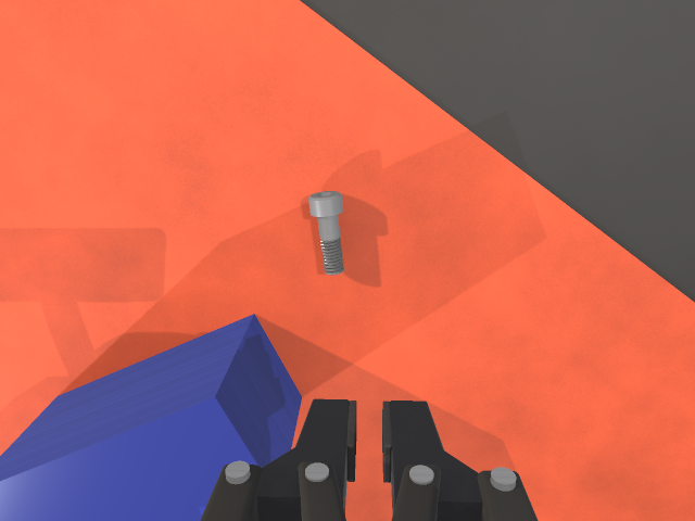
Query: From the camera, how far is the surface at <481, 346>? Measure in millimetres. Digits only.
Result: 280
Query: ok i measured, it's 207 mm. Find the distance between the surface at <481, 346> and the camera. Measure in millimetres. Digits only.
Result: 207
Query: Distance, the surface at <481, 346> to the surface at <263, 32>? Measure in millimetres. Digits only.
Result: 137
